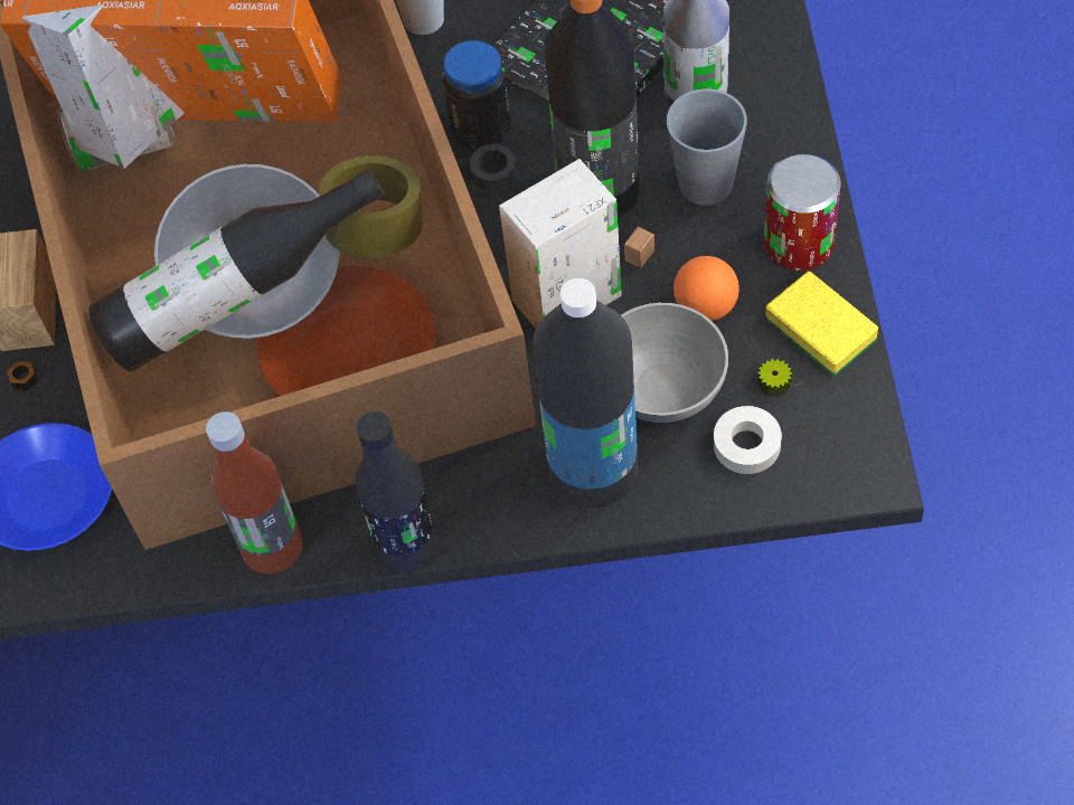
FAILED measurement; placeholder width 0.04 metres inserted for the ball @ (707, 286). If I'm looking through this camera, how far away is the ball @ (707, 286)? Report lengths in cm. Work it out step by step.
True size ≈ 6.4 cm
Edge pixels: (679, 272), (736, 300)
Size in the image = √((736 - 679)² + (300 - 272)²) = 64 px
Focal length ≈ 1950 px
Depth = focal length · true size / size in the image = 1950 · 6.4 / 64 = 195.0 cm
